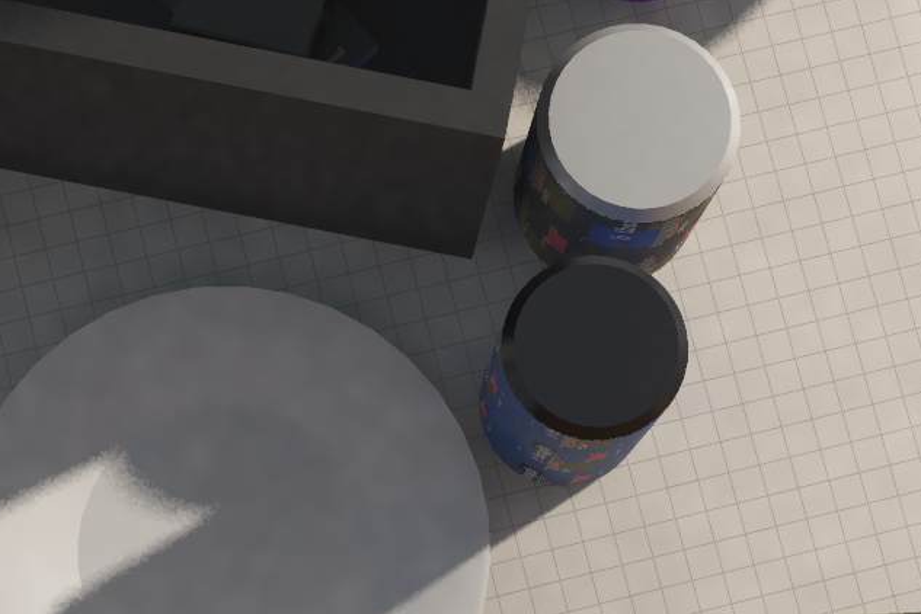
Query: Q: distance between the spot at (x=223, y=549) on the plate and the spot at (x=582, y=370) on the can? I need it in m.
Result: 0.182 m
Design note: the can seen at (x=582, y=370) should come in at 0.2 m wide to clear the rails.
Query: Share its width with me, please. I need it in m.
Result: 0.063 m
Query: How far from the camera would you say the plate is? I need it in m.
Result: 0.935 m
